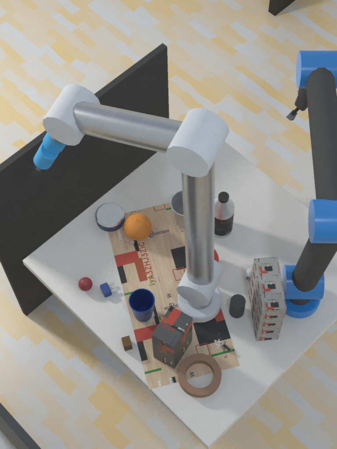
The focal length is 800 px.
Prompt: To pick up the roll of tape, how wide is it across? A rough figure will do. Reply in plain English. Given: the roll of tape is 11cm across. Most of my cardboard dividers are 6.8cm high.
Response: The roll of tape has a width of 11cm.

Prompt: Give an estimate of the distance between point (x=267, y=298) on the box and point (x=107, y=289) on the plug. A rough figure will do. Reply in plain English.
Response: Going straight from point (x=267, y=298) on the box to point (x=107, y=289) on the plug covers 46cm.

